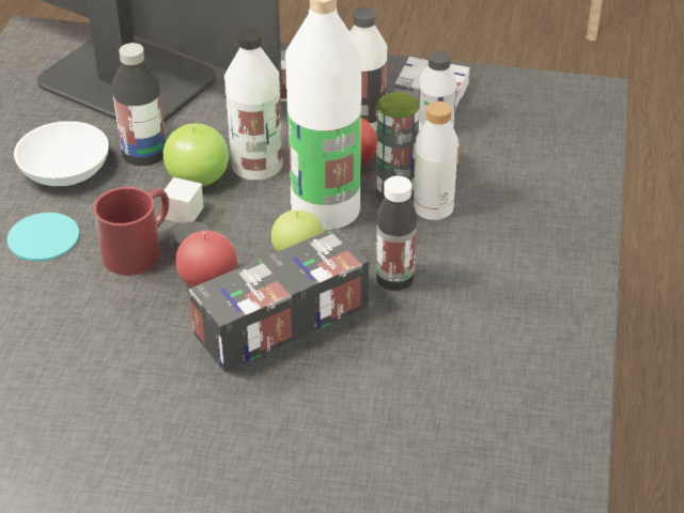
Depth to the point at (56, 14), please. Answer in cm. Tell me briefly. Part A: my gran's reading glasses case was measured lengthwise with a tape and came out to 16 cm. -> 362 cm, roughly.
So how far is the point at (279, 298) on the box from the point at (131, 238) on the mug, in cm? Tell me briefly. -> They're about 22 cm apart.
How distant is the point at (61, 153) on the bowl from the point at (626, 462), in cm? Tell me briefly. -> About 126 cm, straight-line.
